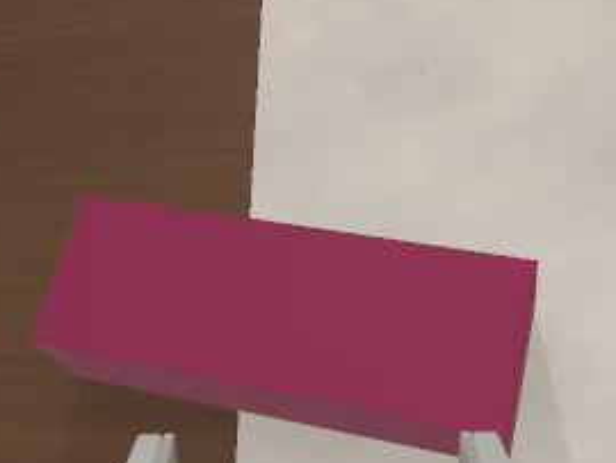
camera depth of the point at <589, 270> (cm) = 33
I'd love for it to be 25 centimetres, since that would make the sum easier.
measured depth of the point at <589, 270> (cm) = 33
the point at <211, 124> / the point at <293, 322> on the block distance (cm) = 12
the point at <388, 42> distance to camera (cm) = 38
